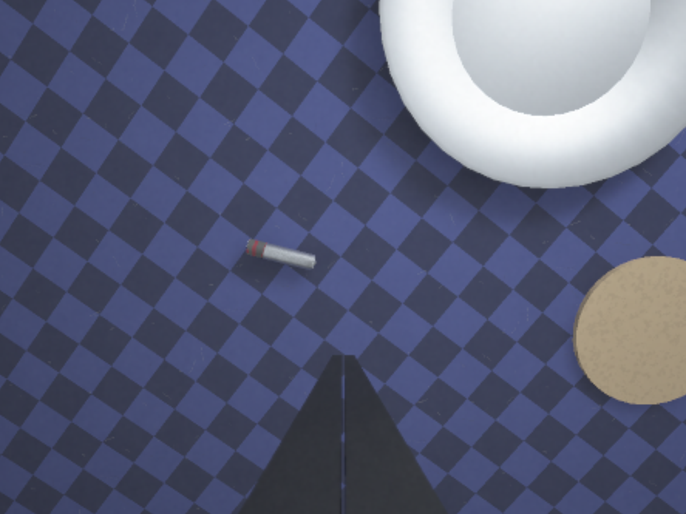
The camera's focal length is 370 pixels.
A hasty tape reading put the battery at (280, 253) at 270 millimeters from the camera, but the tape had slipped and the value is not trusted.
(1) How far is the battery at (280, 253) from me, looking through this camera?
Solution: approx. 241 millimeters
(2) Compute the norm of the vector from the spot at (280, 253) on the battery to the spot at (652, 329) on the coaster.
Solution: approx. 256 millimeters
